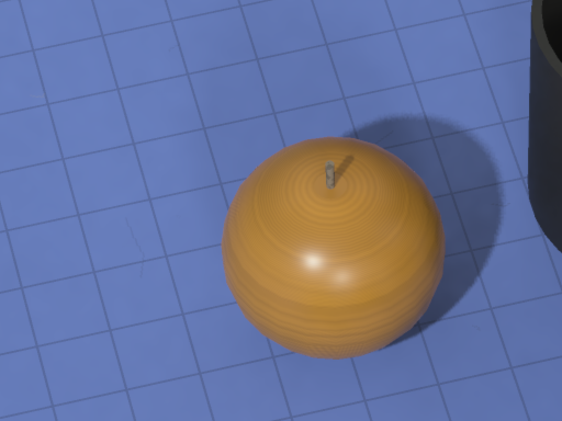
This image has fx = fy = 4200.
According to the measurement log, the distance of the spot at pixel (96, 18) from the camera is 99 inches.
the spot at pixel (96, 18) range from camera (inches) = 99
